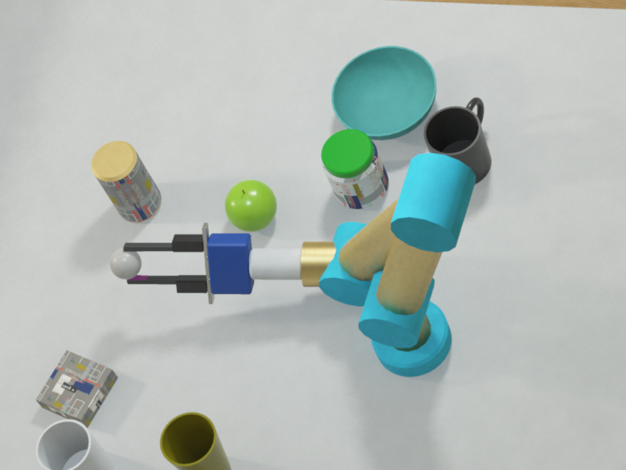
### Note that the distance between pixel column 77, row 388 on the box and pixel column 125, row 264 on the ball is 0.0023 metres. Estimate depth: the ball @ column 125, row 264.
Roughly 2.7 metres.

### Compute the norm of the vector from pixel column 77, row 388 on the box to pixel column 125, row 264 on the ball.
That 0.0023 metres doesn't fit this picture. I'd estimate 0.2 metres.

